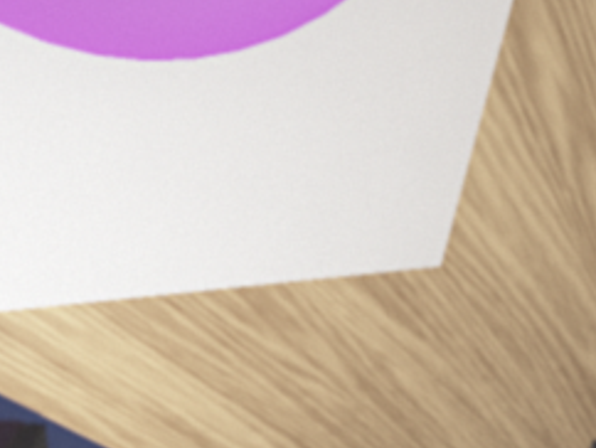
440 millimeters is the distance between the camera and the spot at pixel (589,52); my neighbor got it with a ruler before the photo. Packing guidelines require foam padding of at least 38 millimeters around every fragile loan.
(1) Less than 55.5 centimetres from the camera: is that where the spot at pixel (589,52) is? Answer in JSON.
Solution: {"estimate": true}
